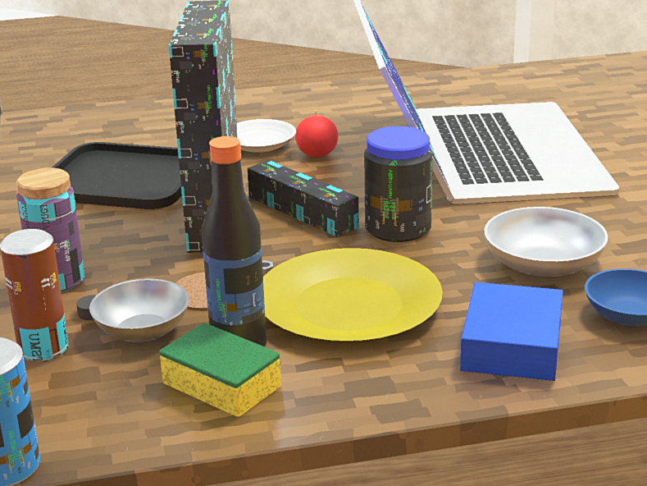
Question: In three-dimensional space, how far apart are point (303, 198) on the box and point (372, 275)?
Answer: 0.18 metres

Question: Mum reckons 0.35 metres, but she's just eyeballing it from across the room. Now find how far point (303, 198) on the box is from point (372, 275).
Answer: 0.18 metres

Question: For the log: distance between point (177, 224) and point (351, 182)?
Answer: 0.26 metres

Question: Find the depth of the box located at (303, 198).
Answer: 1.46 metres

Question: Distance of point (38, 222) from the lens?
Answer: 1.28 metres

